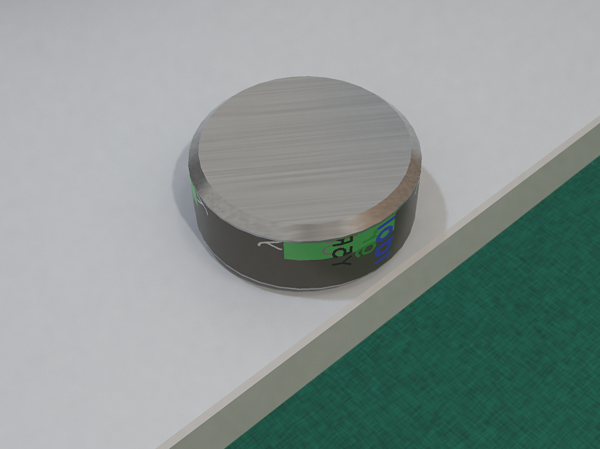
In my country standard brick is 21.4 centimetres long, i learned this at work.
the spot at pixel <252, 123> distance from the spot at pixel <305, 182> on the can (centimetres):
3.6
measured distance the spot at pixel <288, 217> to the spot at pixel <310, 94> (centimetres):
6.3
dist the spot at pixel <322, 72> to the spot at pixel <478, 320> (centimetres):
82.9
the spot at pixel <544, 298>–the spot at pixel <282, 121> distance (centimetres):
94.1
